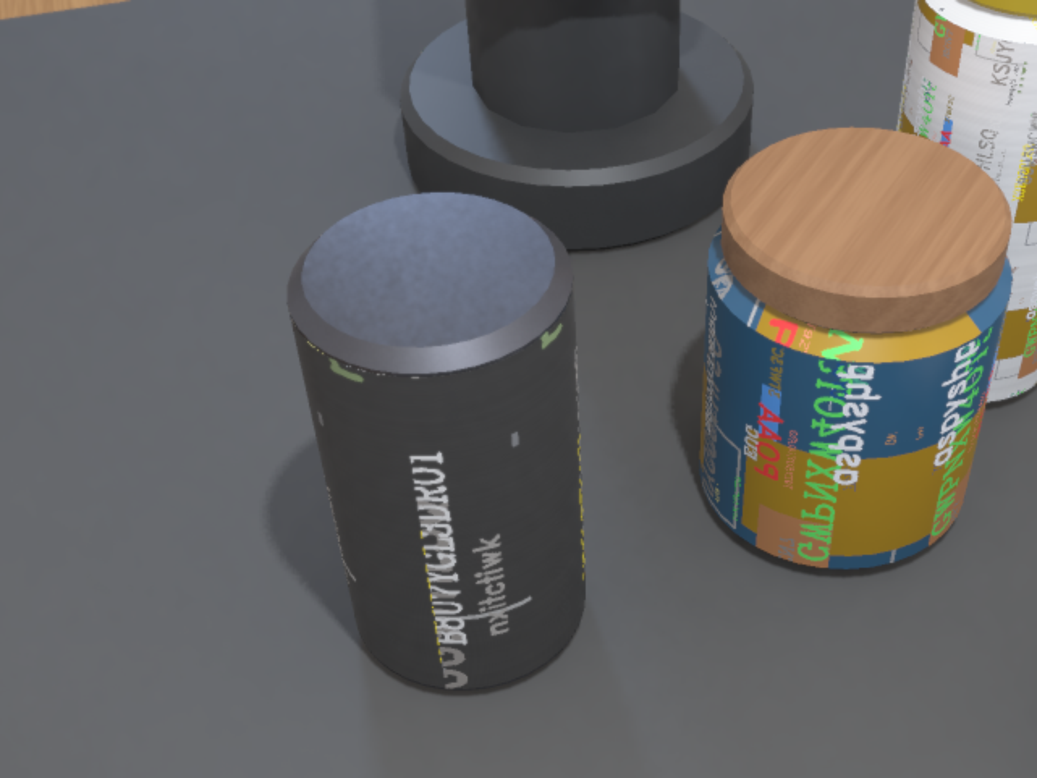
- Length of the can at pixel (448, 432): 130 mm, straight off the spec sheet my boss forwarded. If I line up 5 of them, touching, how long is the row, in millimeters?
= 650
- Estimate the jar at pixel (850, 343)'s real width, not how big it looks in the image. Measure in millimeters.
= 76
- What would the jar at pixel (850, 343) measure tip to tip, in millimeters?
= 122
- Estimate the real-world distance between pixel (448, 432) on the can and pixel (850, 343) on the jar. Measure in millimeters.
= 105
